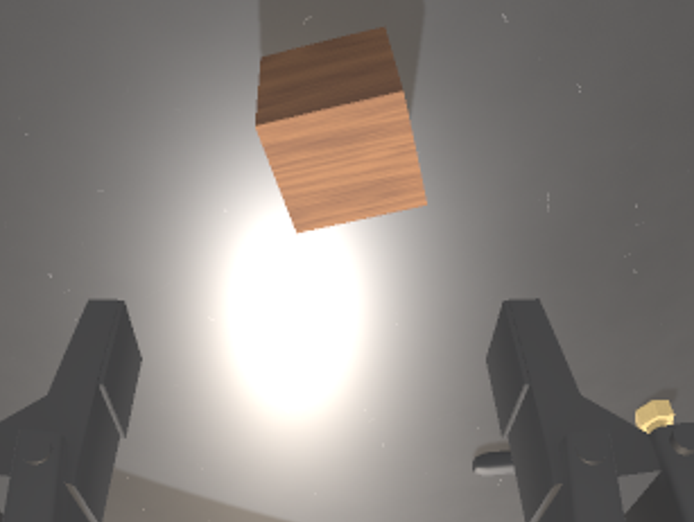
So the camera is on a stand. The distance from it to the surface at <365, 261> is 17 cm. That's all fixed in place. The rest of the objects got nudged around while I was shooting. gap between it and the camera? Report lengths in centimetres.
17 cm.
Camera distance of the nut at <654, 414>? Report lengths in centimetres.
Around 23 cm.
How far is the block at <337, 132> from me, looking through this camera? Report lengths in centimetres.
Around 11 cm.
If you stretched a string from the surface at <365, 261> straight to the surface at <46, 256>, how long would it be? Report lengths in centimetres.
Around 8 cm.
